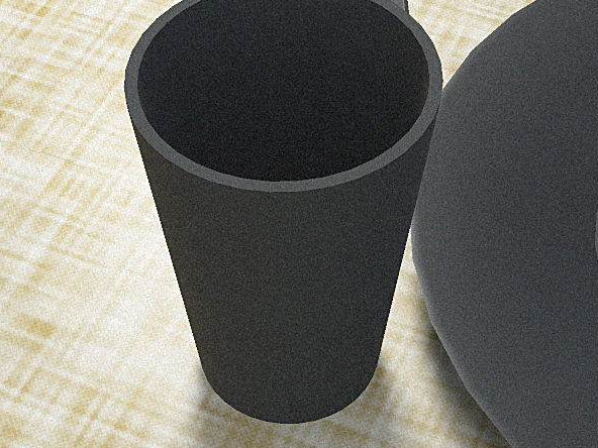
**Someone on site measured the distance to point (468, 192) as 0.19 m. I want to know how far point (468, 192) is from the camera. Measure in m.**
0.19 m

